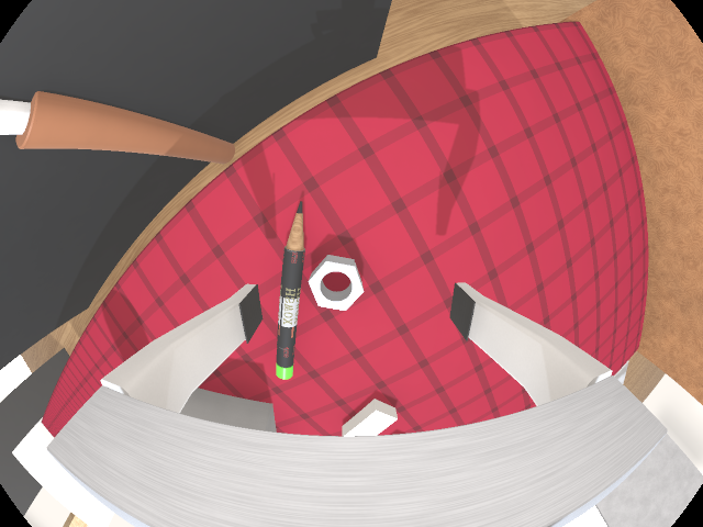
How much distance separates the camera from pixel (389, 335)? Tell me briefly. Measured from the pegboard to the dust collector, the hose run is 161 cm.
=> Looks like 19.8 cm.
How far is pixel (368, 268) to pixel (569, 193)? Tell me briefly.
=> Estimated: 19.6 cm.
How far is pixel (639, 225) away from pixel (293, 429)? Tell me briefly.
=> Roughly 48.7 cm in a straight line.
